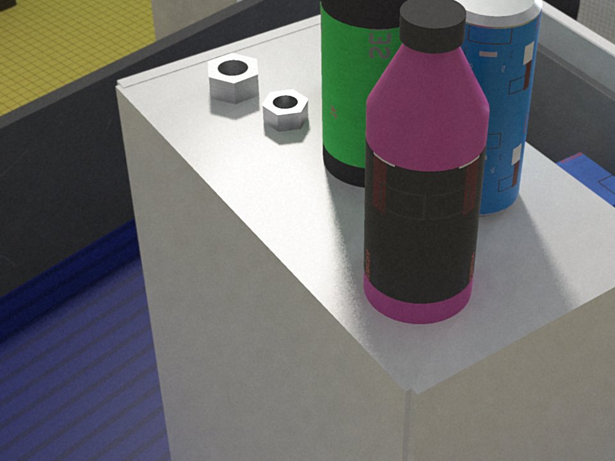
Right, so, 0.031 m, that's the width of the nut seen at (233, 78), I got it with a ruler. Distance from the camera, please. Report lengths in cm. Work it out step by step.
Real size ≈ 3.1 cm, as given
Opposite edges: (209, 80), (257, 76)
Apparent size = sqrt((257 - 209)^2 + (80 - 76)^2) = 48 px
Focal length ≈ 1130 px
Distance = focal length * real size / apparent size = 1130 * 3.1 / 48 = 73.0 cm
